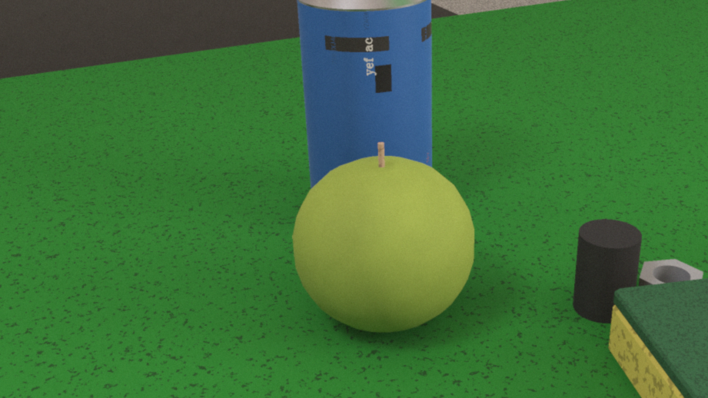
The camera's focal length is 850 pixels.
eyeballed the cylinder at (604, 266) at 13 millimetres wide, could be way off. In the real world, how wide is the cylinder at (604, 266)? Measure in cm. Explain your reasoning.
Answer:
Distance from the camera ~ 36.2 cm
Edge pixels: (576, 268), (636, 273)
Span in the image = sqrt((636 - 576)**2 + (273 - 268)**2) = 60 px
True span = distance from the camera * span in the image / focal length = 36.2 * 60 / 850 = 2.6 cm
